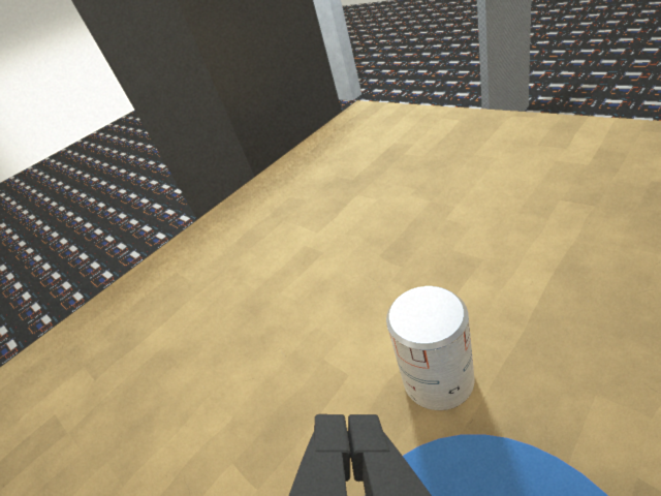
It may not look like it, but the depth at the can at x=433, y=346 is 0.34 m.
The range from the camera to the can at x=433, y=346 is 0.34 m.
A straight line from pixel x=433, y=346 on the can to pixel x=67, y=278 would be 2.154 m long.
